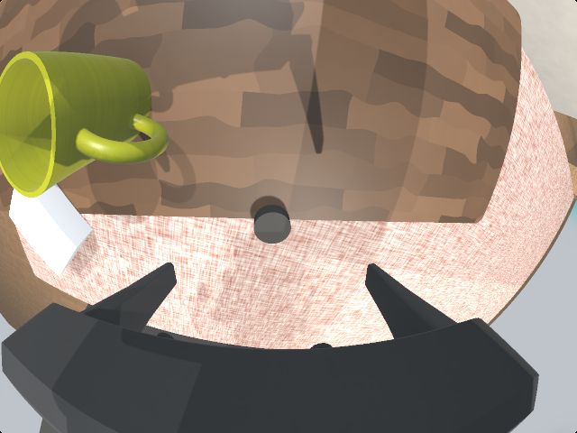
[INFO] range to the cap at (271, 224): 6.7 in
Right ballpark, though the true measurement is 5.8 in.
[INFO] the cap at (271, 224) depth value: 5.8 in
